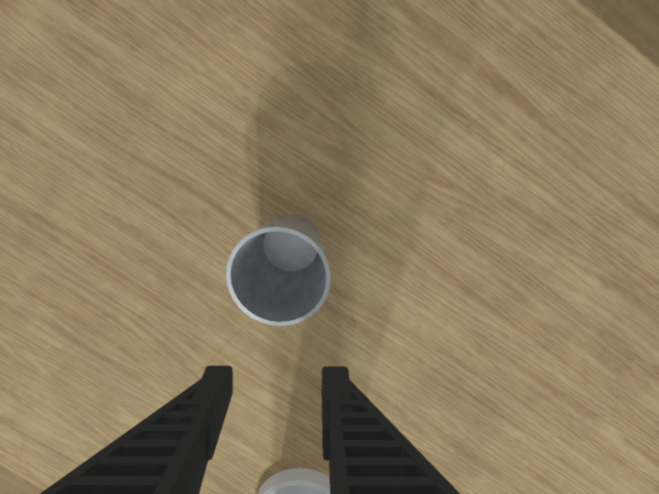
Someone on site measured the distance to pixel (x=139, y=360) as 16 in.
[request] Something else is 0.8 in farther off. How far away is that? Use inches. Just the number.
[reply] 16.8
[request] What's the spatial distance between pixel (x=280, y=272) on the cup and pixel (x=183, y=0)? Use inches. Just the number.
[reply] 6.9
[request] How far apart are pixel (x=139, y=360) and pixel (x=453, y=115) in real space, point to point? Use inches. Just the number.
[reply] 10.7
